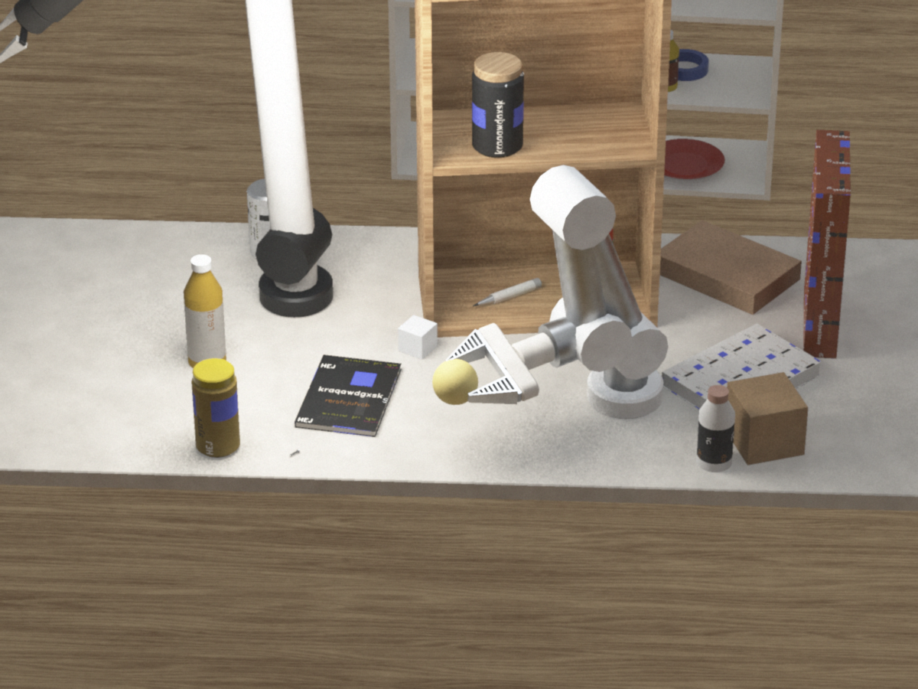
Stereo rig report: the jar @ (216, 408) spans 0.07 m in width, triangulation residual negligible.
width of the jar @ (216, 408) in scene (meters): 0.07
